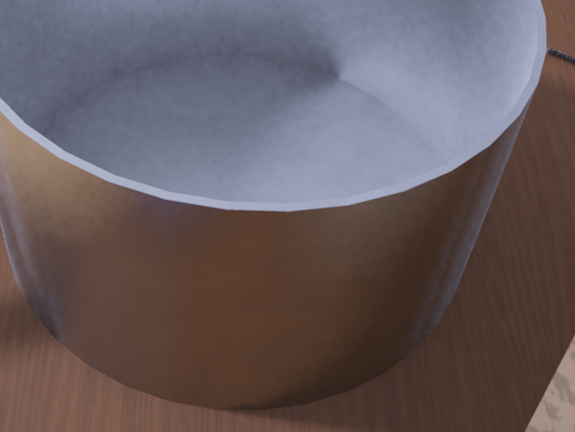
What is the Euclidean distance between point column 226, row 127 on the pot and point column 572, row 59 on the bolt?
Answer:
About 17.9 centimetres
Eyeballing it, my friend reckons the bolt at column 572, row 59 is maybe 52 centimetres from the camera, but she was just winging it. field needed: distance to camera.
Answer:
About 52.4 centimetres
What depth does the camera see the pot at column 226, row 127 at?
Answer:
About 47.3 centimetres
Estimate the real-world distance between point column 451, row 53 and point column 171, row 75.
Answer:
About 13.4 centimetres
